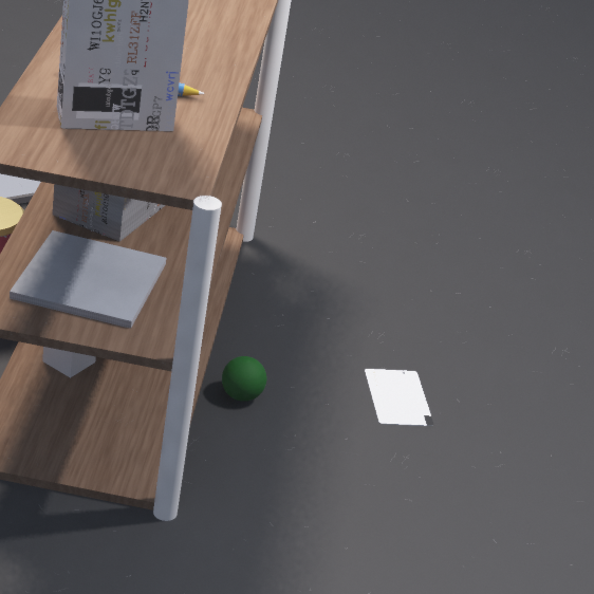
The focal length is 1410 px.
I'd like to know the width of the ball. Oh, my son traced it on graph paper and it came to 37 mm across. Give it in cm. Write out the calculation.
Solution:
True span ≈ 3.7 cm (given)
There's nothing to calculate: the width is 3.7 cm.
